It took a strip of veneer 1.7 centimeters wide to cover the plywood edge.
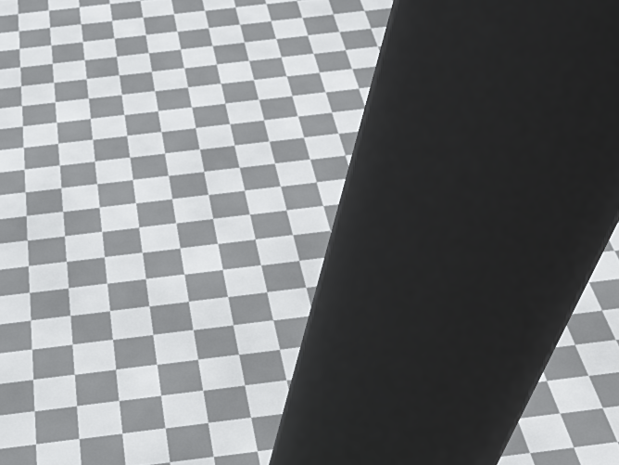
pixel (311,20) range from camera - 100.3 centimeters
